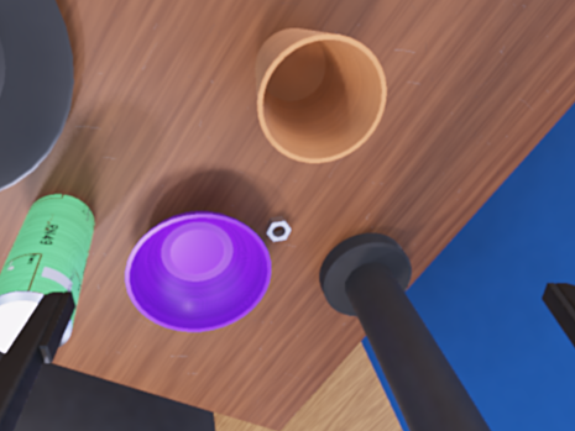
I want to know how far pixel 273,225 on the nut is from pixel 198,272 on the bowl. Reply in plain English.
That's roughly 8.5 cm.
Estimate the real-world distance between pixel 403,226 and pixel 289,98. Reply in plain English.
Roughly 18 cm in a straight line.
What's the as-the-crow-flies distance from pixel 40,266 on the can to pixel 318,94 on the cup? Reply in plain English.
23.8 cm or so.
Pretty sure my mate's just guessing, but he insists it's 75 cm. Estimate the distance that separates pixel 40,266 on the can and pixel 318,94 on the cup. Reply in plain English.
Close to 23.8 cm.
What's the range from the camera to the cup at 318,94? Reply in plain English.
Its depth is about 40.3 cm.
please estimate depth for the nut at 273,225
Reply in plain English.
Estimated at 45.8 cm.
